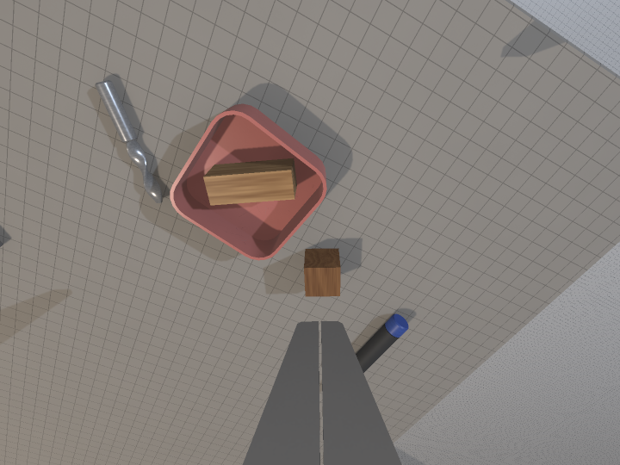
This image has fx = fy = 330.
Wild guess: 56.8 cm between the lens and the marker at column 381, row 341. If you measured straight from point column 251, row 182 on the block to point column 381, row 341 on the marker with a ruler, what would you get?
I'd say 19.9 cm.
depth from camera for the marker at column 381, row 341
About 31.7 cm from the camera.
